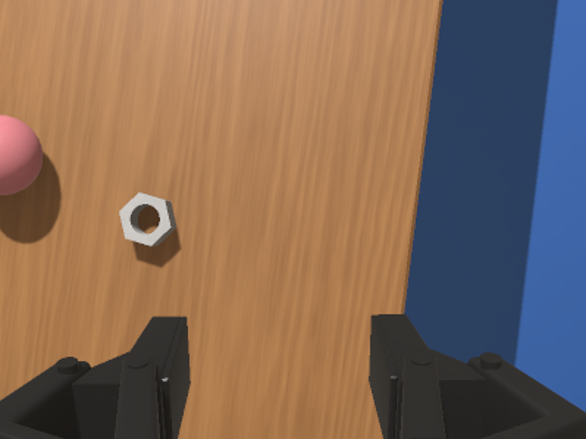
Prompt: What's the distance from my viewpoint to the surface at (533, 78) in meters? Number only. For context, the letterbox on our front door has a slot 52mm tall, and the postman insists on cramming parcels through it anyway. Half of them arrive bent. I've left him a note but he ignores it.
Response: 1.09

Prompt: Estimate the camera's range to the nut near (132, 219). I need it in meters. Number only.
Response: 0.352

